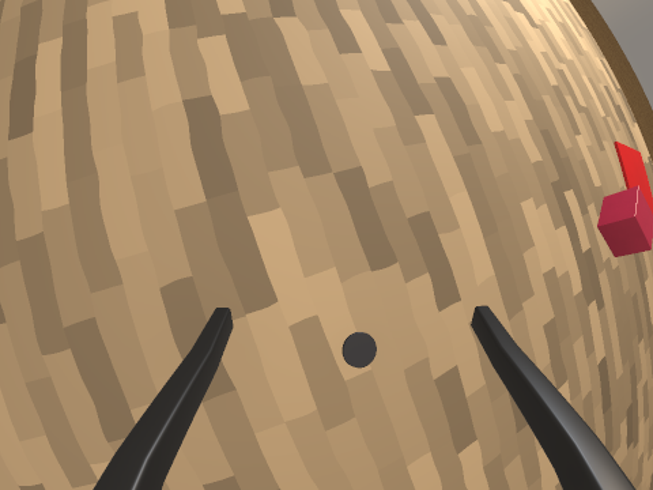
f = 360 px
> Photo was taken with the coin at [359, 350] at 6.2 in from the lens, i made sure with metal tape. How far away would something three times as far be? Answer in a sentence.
Going by the figure you gave, it's 18.6 in.
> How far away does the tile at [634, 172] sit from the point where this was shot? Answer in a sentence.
In camera coordinates, the tile at [634, 172] has a depth of 11.6 in.
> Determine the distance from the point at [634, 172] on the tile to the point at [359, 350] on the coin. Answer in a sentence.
From the point at [634, 172] on the tile to the point at [359, 350] on the coin it is 15.3 in.
